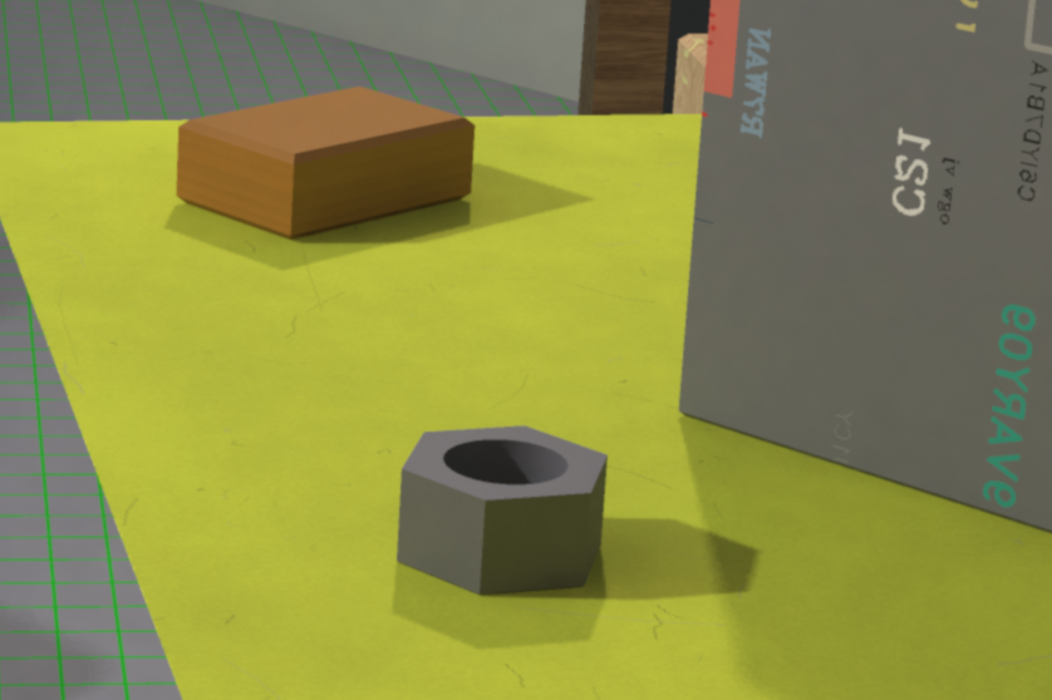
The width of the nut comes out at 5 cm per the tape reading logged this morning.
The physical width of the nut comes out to 5 cm.
